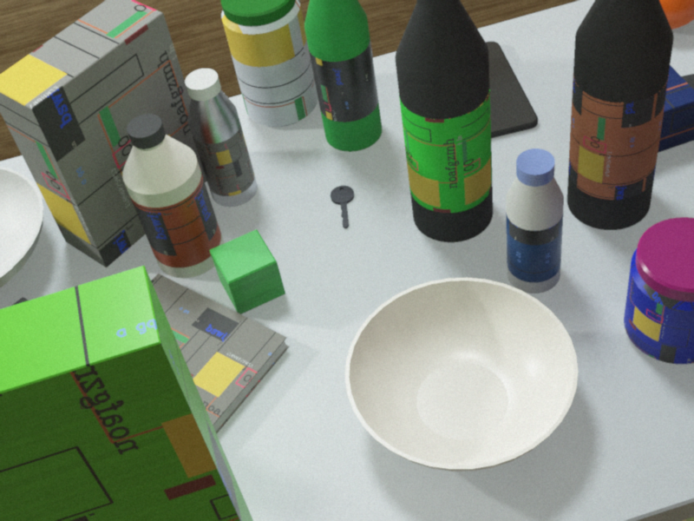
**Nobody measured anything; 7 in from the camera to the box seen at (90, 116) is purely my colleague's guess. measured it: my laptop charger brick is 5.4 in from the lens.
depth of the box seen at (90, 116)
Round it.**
About 34 in.

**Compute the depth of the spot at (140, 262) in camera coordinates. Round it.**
About 38 in.

